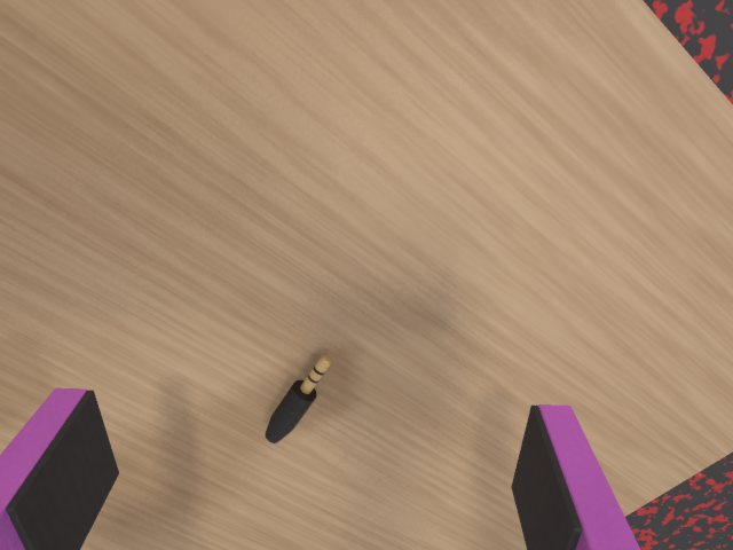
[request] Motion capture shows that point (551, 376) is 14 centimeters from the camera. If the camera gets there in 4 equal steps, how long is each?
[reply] 3.5 centimeters
